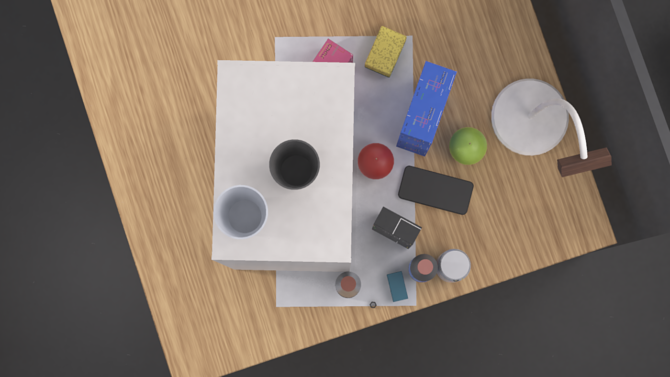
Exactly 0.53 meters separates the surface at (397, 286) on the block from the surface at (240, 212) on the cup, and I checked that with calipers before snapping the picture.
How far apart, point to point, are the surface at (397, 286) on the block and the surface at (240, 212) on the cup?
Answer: 0.53 meters
